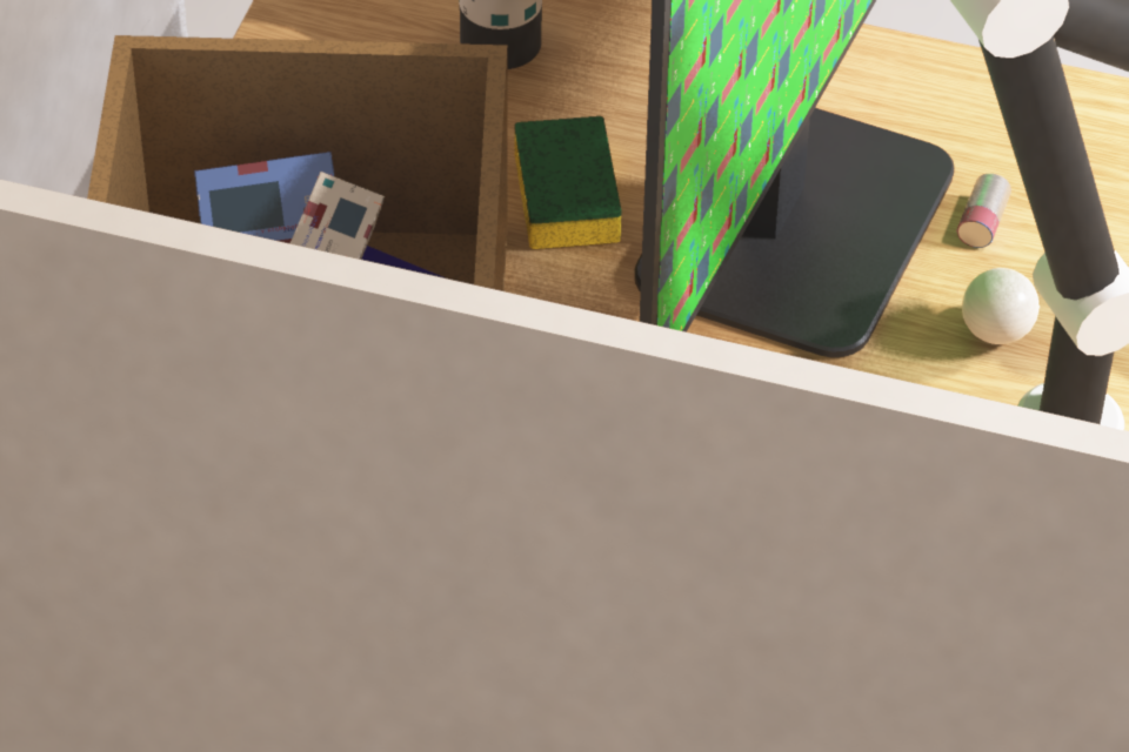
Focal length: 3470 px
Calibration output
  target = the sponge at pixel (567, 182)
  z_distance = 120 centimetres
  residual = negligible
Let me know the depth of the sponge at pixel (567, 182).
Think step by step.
Distance ≈ 120.0 cm (from the question)
There's nothing to calculate: the depth is 120.0 cm.
